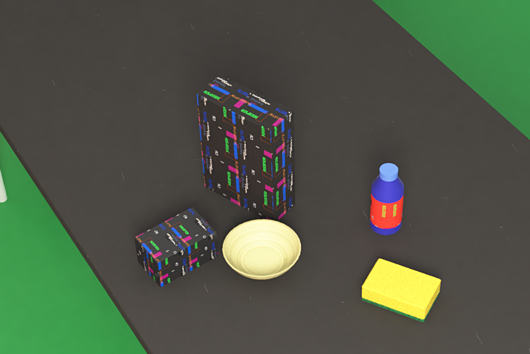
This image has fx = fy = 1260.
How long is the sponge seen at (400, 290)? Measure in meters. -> 0.11 m.
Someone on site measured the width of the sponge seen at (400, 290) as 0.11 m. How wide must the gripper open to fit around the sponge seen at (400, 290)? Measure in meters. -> 0.11 m.
